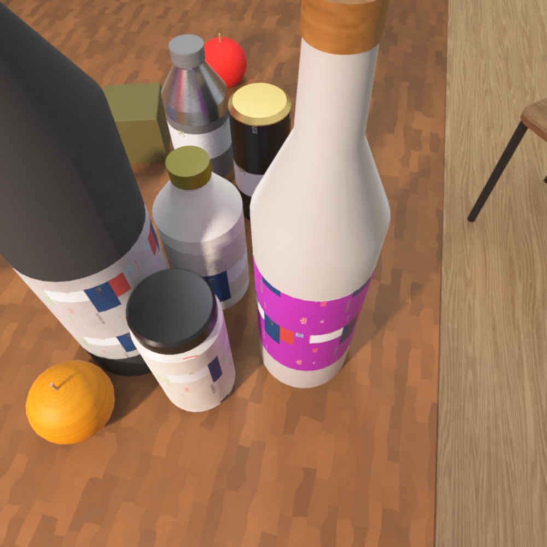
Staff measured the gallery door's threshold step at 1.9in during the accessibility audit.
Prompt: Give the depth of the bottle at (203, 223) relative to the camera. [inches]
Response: 13in

